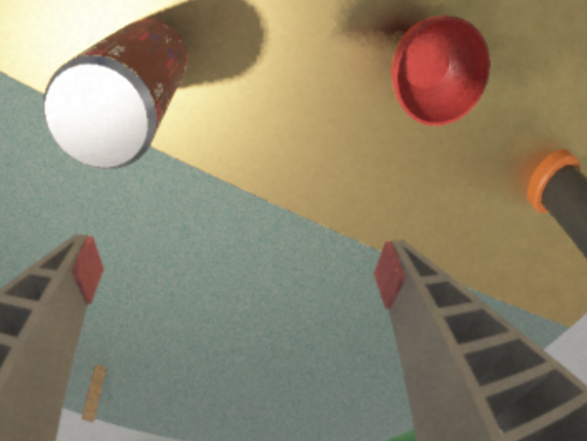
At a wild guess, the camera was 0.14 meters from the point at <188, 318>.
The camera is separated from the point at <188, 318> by 1.851 meters.
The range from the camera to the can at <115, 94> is 0.145 meters.
